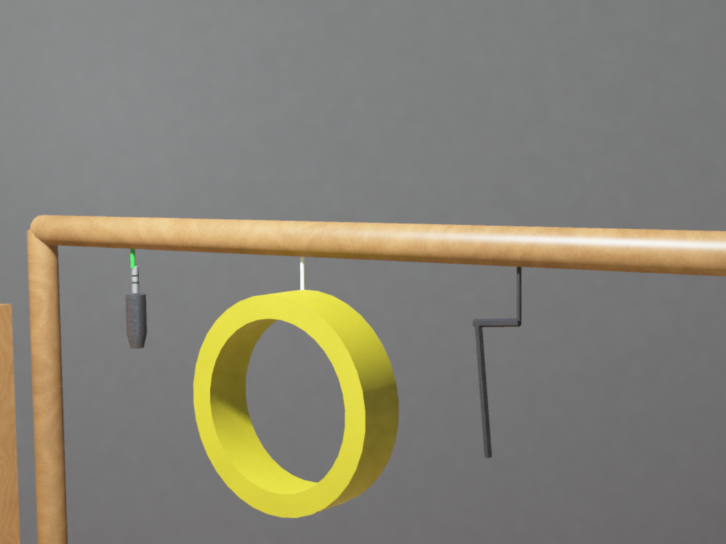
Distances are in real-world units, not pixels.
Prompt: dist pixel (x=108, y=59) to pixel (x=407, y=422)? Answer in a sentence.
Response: That's roughly 131.3 cm.

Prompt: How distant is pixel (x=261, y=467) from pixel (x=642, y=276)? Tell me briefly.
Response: Looks like 330.2 cm.

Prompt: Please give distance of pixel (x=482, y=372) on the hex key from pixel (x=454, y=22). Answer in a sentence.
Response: It comes to 318.3 cm.

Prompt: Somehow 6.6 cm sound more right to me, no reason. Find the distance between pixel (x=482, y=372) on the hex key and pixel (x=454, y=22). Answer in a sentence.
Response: I get 318.3 cm.

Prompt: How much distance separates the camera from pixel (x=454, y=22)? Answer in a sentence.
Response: It's roughly 359.7 cm from the lens.

